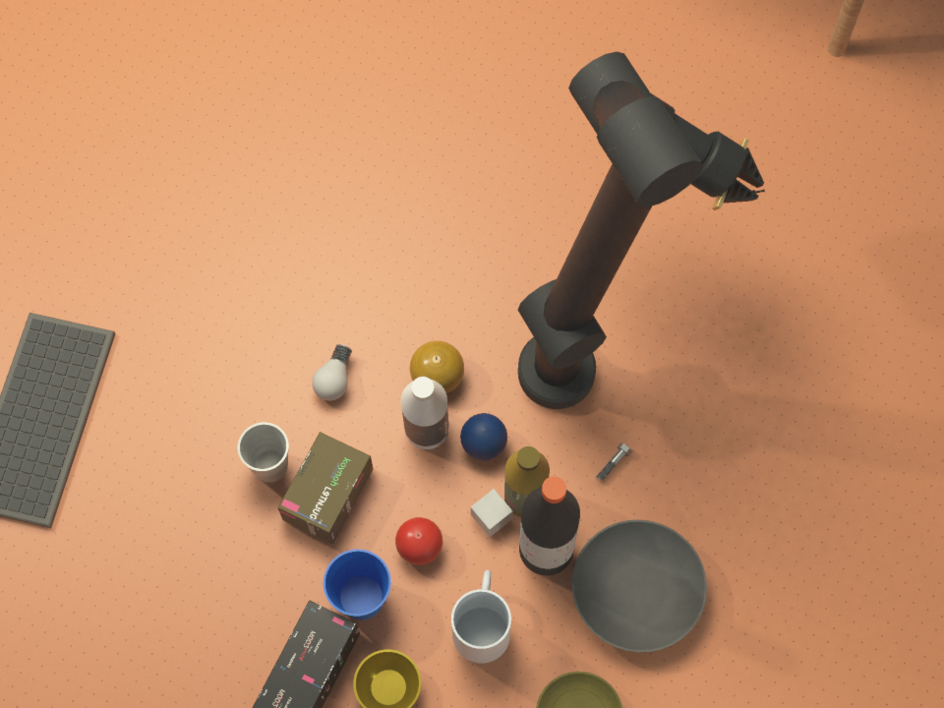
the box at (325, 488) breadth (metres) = 0.09
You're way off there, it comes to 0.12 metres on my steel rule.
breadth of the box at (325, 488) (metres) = 0.12
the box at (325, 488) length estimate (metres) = 0.18
